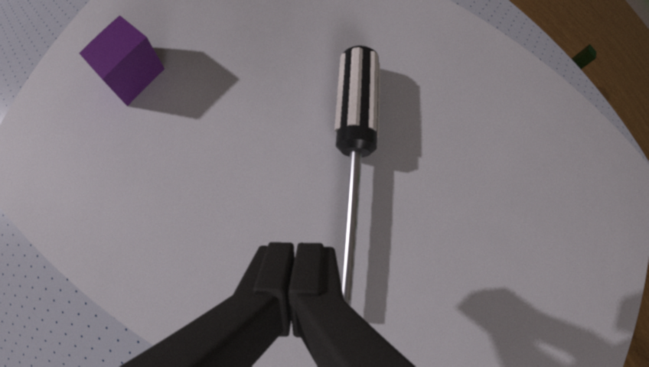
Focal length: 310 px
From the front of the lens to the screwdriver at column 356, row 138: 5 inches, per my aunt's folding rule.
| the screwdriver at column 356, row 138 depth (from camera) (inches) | 5 |
